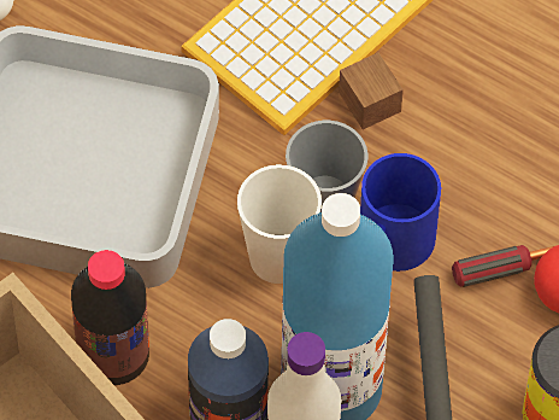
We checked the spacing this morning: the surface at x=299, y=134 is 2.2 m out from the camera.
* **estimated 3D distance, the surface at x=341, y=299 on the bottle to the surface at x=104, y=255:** 0.2 m.
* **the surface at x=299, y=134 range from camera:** 2.2 m.
